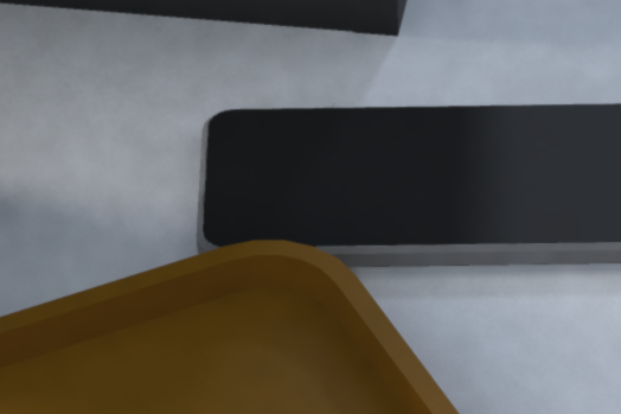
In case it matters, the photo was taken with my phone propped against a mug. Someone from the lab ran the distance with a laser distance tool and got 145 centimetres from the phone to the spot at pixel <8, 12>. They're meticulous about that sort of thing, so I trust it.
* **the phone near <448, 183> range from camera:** 133.6 centimetres
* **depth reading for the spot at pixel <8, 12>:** 145 centimetres
